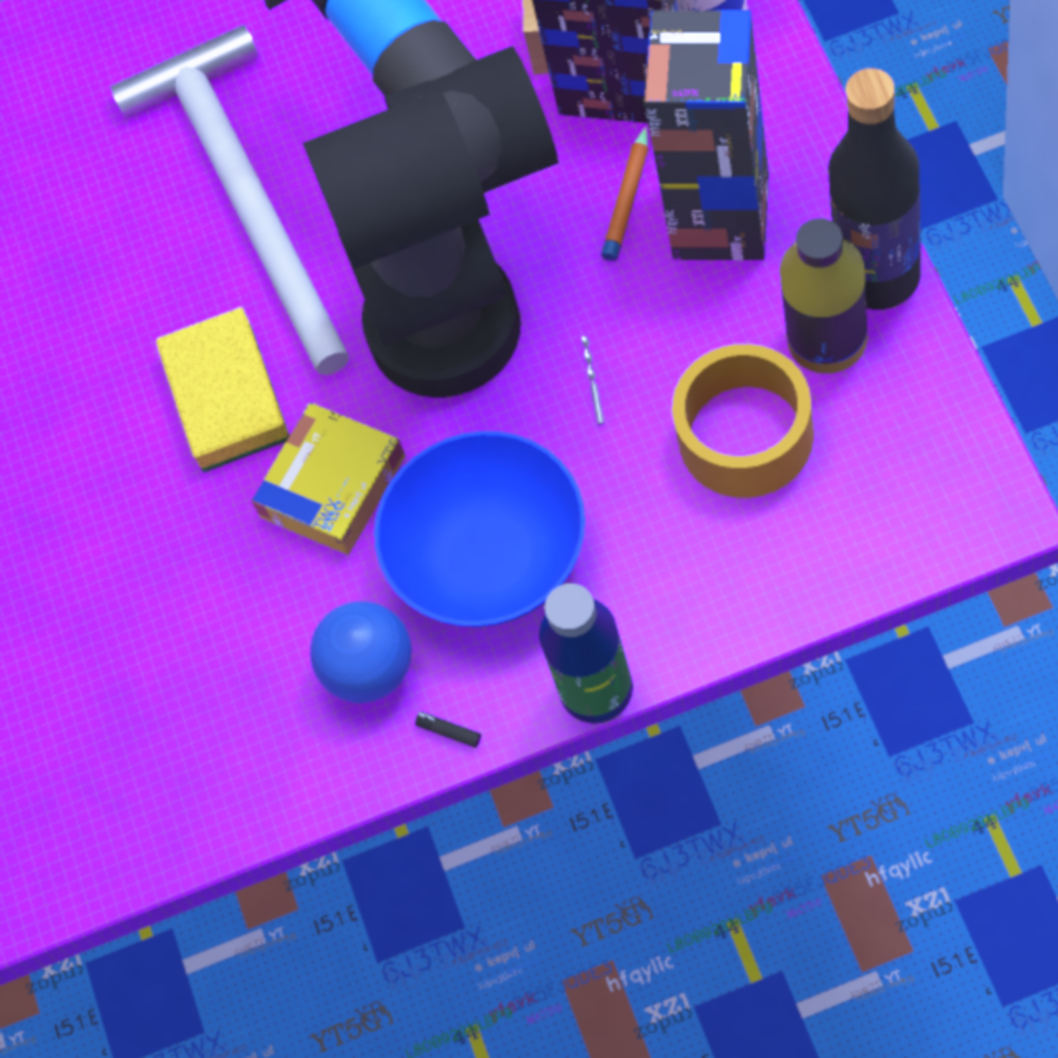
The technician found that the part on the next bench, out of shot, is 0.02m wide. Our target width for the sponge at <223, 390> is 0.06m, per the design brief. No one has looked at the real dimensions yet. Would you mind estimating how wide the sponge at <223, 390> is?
0.07m
